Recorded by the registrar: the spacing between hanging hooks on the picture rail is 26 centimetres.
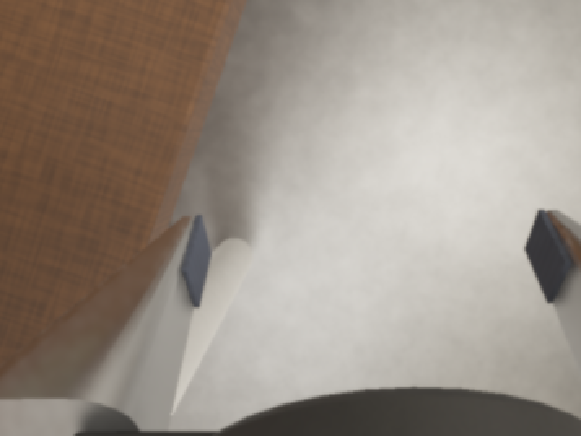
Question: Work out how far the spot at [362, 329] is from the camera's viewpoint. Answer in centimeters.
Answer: 119 centimetres

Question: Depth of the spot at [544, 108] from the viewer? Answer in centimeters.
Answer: 108 centimetres

